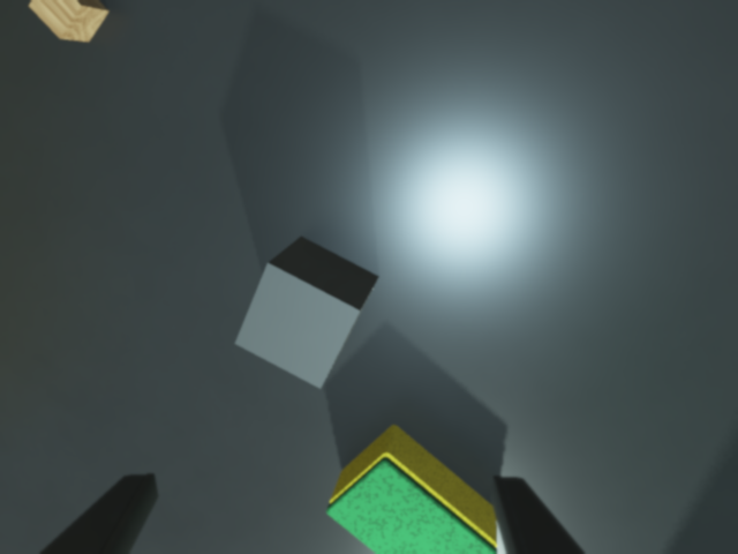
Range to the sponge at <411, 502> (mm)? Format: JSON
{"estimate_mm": 301}

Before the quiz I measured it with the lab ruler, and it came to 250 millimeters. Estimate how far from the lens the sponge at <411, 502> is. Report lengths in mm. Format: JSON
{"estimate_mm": 250}

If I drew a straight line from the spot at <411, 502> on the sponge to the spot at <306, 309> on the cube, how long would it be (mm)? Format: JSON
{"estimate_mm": 110}

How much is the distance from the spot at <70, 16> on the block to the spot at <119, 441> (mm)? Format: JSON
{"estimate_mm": 233}

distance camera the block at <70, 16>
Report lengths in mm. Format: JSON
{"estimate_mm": 219}

